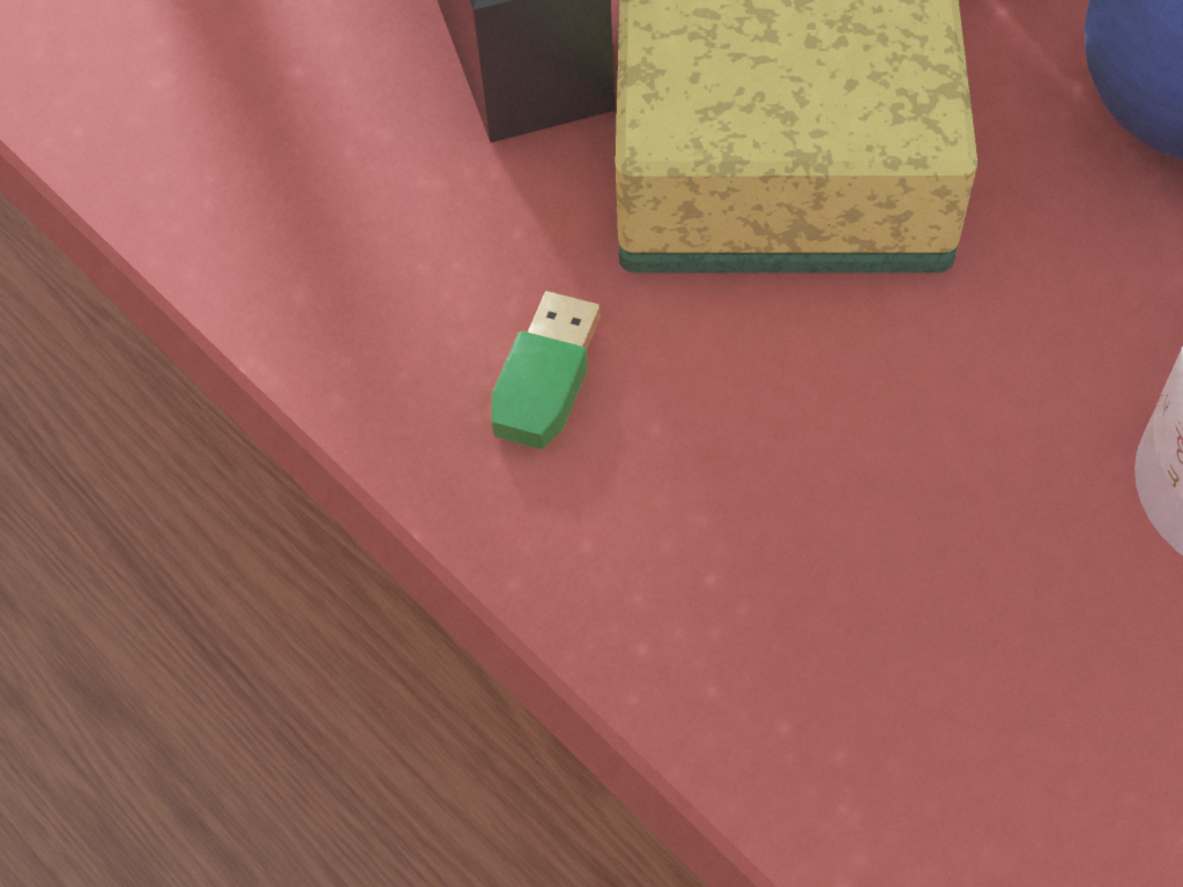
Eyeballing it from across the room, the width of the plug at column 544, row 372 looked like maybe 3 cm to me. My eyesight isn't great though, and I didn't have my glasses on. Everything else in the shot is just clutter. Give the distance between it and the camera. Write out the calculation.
True size ≈ 1.6 cm
Edges: (508, 355), (580, 384)
Size in pixels = √((580 − 508)² + (384 − 355)²) = 78 px
Focal length ≈ 1700 px
Depth = focal length × true size / size in pixels = 1700 × 1.6 / 78 = 34.9 cm
